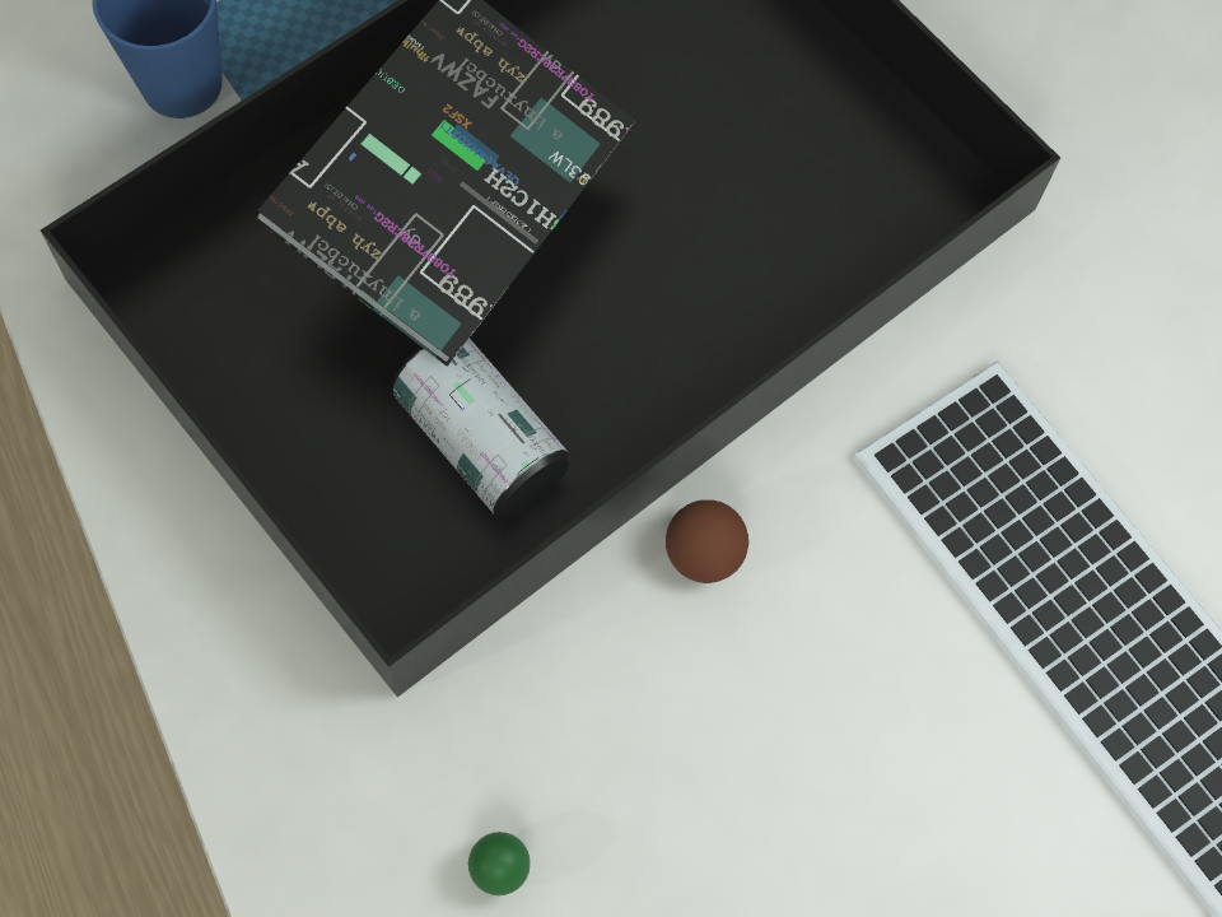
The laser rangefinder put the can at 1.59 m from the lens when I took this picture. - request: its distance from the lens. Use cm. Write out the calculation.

Distance from the camera = 159.0 cm (as stated)
Answer: 159.0 cm
